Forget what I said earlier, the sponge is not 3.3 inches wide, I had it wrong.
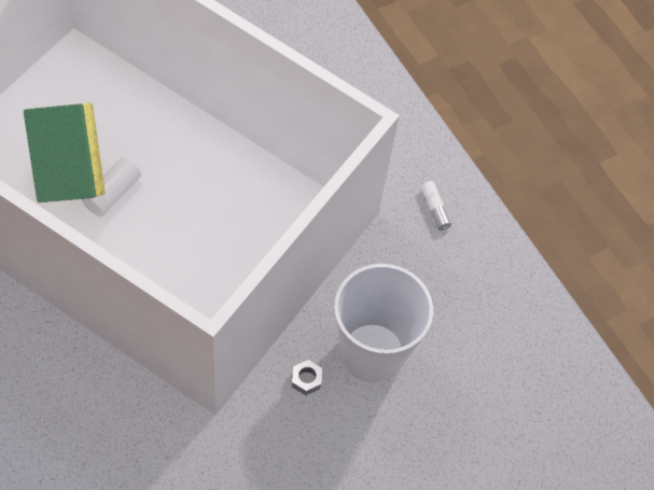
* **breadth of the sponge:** 2.4 inches
